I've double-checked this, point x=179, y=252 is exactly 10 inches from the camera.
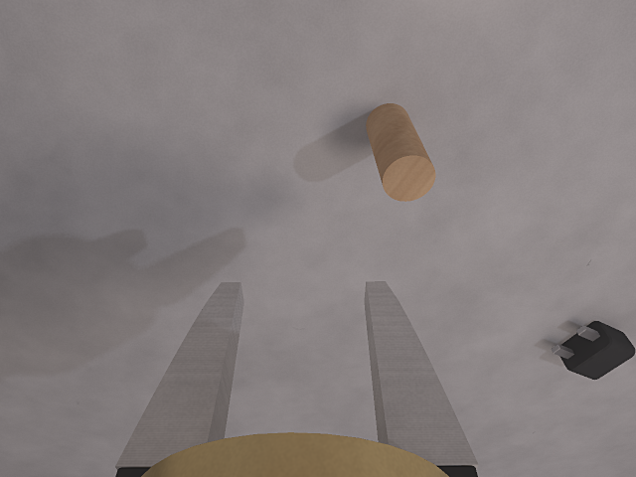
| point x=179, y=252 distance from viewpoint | 10 inches |
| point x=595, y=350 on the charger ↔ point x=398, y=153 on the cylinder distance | 9 inches |
